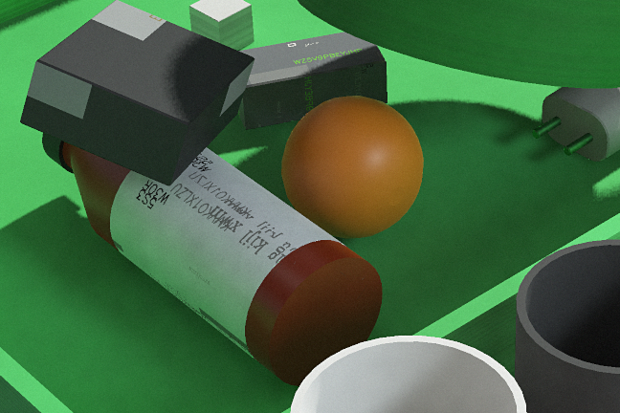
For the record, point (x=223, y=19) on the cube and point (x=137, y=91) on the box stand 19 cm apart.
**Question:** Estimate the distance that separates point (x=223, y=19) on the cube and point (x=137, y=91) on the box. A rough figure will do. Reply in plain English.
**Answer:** 19 cm

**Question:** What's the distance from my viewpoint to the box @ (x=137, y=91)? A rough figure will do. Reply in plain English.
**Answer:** That's 79 cm.

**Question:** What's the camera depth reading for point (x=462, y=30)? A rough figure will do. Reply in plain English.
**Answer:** Depth: 79 cm.

